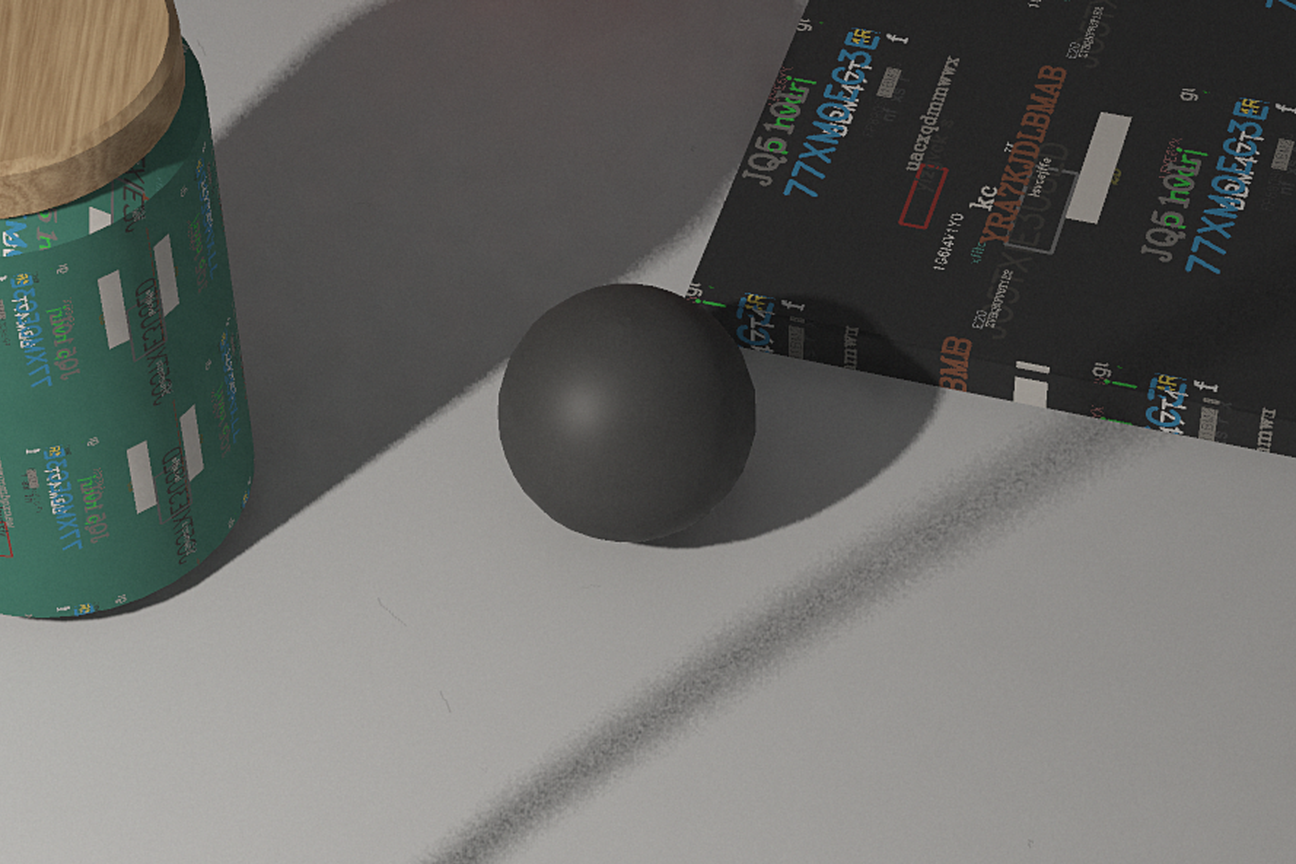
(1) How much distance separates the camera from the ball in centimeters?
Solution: Roughly 85.6 centimetres
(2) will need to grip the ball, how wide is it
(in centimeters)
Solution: Roughly 5.5 centimetres
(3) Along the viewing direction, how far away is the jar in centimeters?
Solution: Roughly 80.8 centimetres
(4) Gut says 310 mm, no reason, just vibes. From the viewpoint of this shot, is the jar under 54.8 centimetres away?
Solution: No
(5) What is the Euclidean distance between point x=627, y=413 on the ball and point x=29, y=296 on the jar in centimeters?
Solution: Roughly 13.1 centimetres
